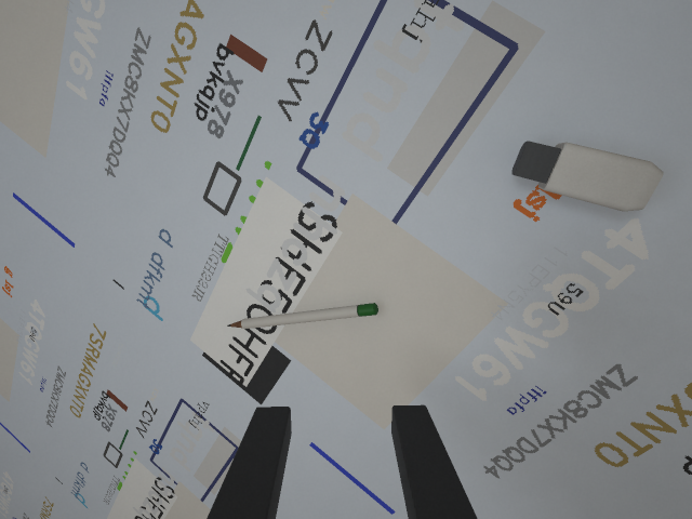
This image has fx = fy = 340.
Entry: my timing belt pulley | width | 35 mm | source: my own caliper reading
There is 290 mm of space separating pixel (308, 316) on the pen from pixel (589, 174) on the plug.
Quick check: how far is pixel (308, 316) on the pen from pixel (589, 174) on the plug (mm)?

290 mm.

